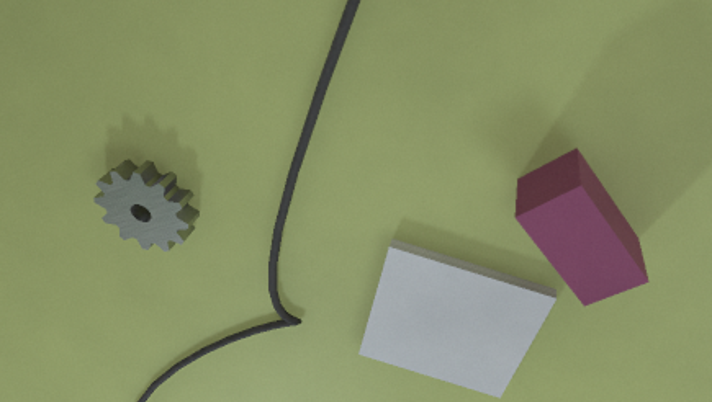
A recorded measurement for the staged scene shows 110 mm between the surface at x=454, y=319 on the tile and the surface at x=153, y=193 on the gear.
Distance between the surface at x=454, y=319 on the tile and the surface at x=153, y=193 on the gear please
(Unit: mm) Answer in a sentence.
Going straight from the surface at x=454, y=319 on the tile to the surface at x=153, y=193 on the gear covers 110 mm.
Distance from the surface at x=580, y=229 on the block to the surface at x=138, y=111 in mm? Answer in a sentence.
The Euclidean distance from the surface at x=580, y=229 on the block to the surface at x=138, y=111 measures 139 mm.
